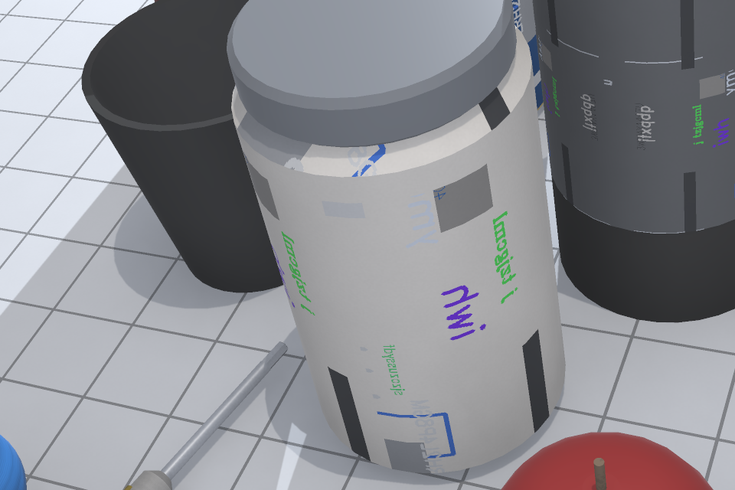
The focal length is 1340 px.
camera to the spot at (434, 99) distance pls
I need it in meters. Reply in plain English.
0.316 m from the camera.

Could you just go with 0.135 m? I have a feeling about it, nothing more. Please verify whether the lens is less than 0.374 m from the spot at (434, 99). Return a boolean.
true

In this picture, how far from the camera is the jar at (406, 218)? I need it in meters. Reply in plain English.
It's roughly 0.333 m from the lens.

